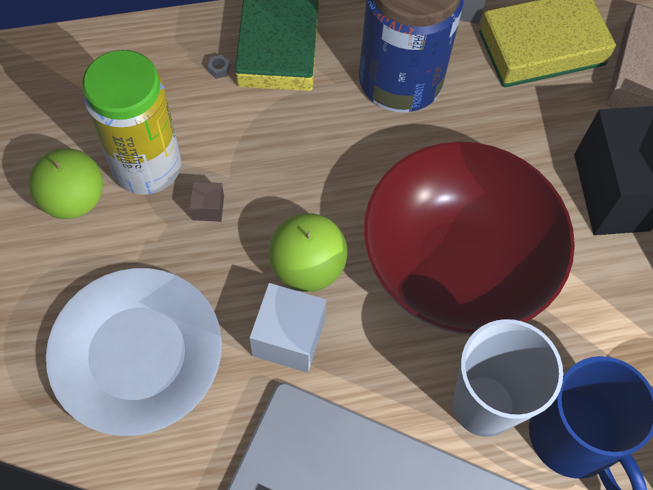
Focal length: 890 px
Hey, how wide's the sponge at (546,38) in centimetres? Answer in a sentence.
Edge to edge, the sponge at (546,38) spans 7.9 cm.
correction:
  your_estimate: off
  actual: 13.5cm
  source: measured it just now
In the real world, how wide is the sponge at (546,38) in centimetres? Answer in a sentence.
The span of the sponge at (546,38) from edge to edge is 13.5 cm.
